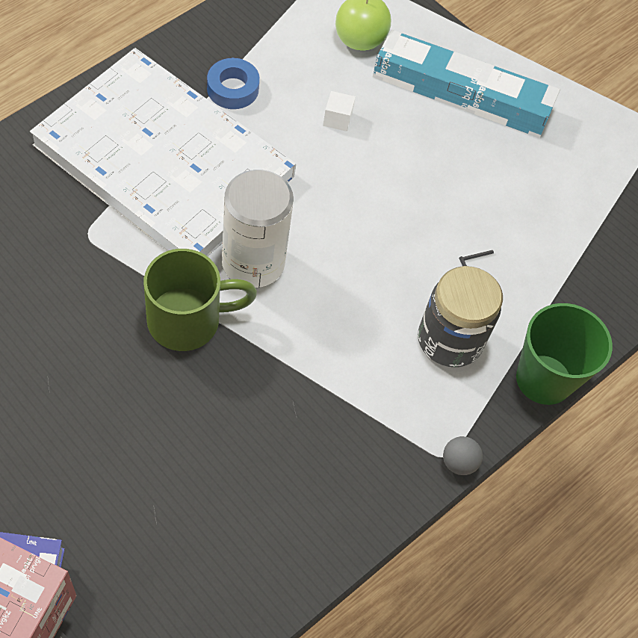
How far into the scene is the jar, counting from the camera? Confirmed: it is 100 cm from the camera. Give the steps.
Distance ≈ 100.0 cm (your figure)
Answer: 100.0 cm
